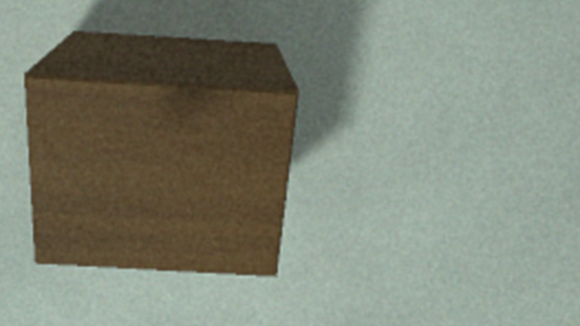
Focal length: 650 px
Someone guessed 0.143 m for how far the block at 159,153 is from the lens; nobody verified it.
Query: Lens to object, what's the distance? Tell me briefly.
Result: It's roughly 0.16 m from the lens.
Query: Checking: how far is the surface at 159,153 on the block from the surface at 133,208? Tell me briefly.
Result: The distance is about 0.017 m.
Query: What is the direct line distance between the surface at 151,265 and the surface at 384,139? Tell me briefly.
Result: Somewhere around 0.101 m.
